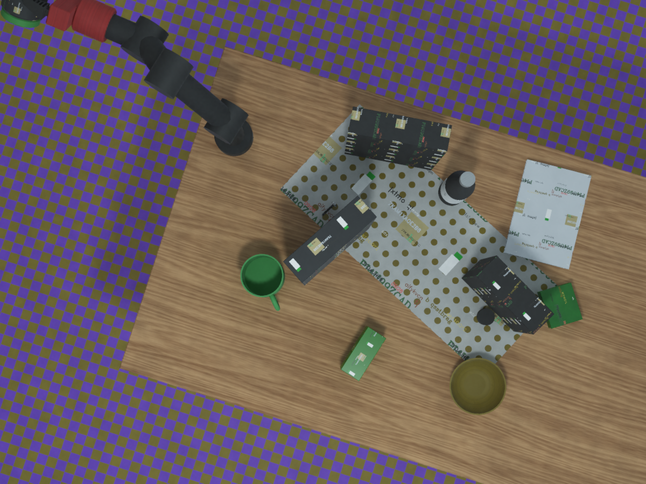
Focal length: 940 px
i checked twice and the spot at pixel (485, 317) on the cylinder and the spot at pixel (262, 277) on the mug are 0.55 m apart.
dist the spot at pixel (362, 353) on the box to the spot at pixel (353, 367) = 0.04 m
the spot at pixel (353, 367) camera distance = 2.21 m
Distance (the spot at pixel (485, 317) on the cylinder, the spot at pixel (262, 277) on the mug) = 0.55 m
